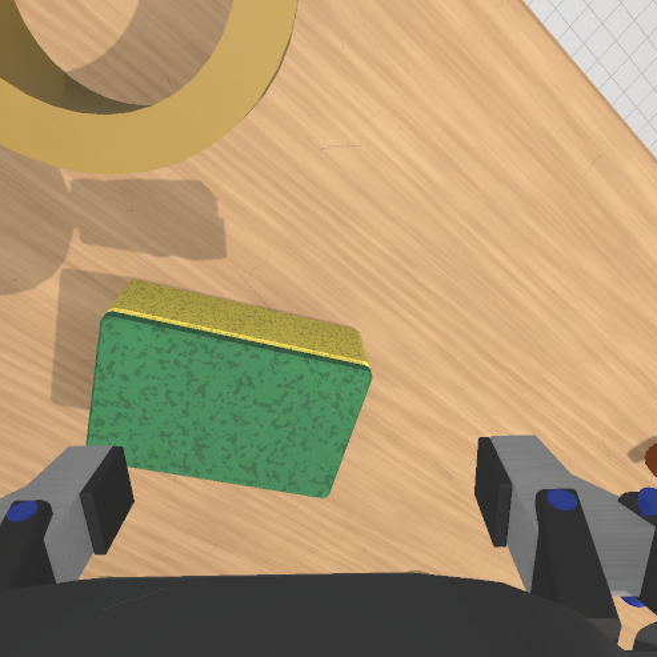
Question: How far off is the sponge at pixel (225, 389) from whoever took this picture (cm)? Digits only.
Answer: 19.1

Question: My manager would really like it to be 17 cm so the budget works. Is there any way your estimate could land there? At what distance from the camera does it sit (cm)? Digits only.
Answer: 19.1

